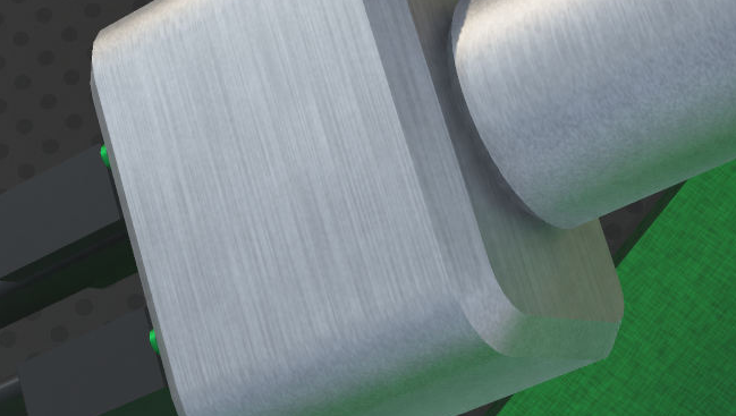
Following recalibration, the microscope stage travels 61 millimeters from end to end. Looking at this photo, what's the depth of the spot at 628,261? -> approximately 1531 millimeters
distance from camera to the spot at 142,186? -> approximately 317 millimeters
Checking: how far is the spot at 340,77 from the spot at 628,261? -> approximately 1252 millimeters
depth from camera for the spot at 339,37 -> approximately 299 millimeters
